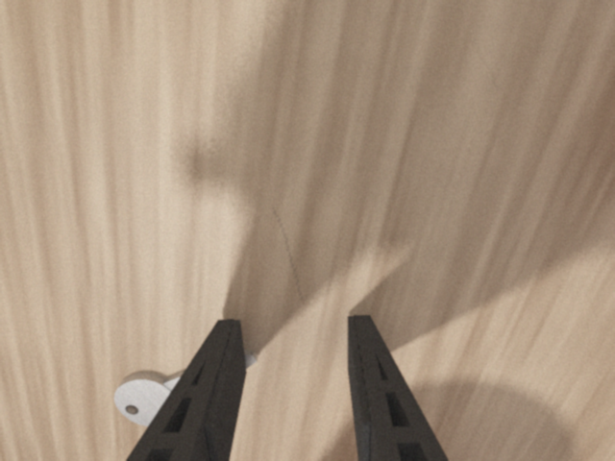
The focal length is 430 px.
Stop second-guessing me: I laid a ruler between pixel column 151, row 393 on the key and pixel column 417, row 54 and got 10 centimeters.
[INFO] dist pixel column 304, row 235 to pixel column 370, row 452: 4.3 centimeters.
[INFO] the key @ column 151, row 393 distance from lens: 10.9 centimeters.
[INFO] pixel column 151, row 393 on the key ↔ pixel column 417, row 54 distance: 10 centimeters.
